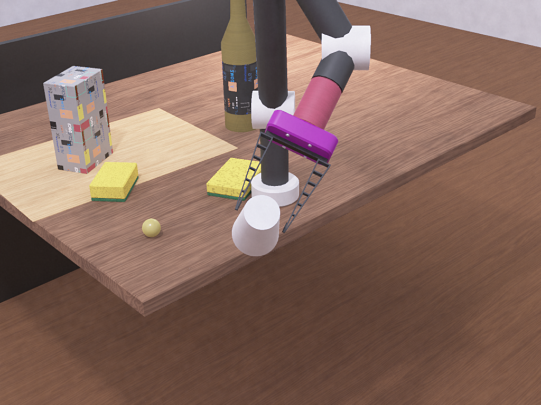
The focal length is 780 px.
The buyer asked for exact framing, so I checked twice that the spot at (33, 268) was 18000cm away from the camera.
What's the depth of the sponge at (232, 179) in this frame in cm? about 141.2cm
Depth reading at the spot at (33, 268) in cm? I think there's been a mix-up: it looks like 219.8cm, not 18000cm.
